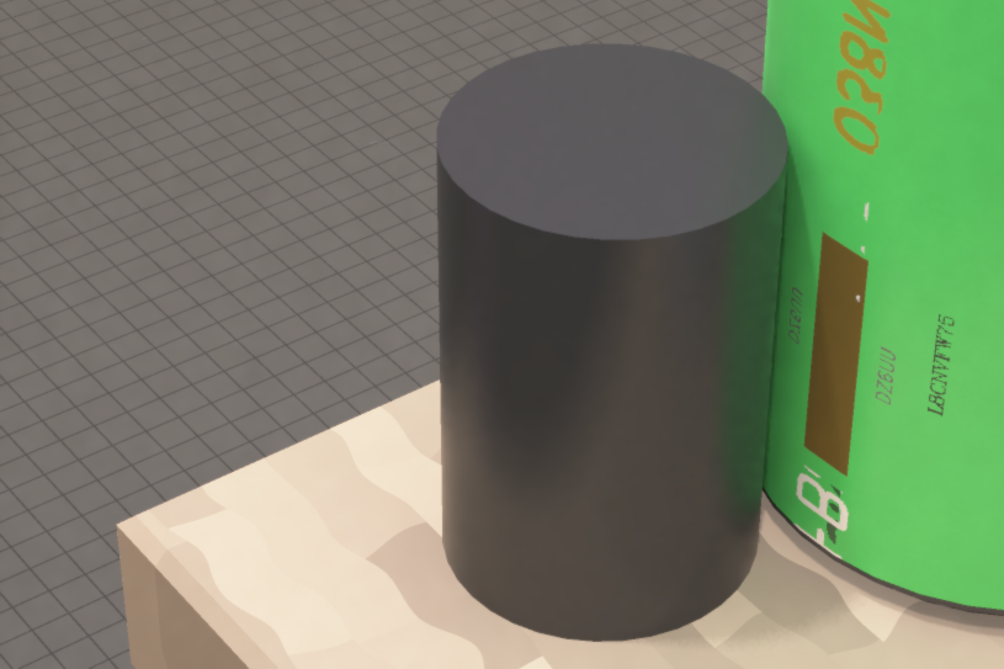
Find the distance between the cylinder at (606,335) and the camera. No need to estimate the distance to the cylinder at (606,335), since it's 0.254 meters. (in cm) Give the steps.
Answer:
Distance = 25.4 cm, as given
So the depth is 25.4 cm.
